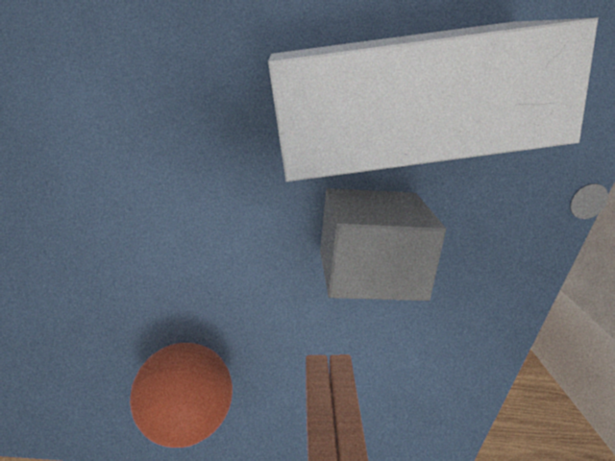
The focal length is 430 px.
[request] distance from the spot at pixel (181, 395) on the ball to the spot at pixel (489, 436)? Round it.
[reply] 133 cm
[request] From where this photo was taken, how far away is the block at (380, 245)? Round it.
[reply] 23 cm
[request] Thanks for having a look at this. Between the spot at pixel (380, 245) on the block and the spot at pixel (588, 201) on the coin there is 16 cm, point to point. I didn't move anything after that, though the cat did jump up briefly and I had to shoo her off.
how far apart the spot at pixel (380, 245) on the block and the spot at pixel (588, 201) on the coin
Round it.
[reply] 16 cm
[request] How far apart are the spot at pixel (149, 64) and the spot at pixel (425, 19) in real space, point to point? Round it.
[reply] 15 cm
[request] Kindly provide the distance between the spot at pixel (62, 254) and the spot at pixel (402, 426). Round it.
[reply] 29 cm
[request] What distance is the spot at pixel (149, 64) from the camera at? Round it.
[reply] 23 cm
